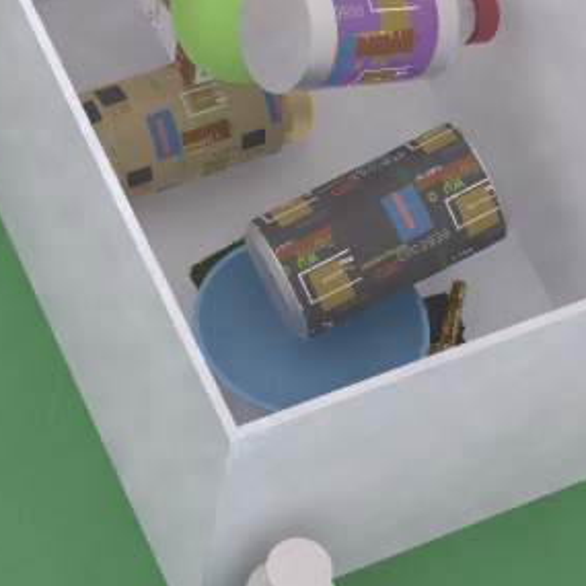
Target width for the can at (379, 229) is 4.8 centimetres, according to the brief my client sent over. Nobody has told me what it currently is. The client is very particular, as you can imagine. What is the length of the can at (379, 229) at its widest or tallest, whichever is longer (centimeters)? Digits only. 12.6
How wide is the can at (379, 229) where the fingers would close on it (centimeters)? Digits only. 6.4
